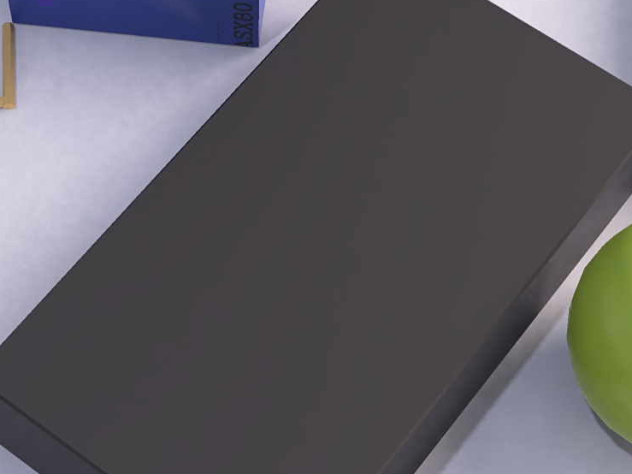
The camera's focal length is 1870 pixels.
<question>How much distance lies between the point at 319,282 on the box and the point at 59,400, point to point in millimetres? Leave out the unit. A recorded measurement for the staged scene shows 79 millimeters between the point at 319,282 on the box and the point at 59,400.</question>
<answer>79</answer>
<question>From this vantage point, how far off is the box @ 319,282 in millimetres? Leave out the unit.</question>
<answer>520</answer>
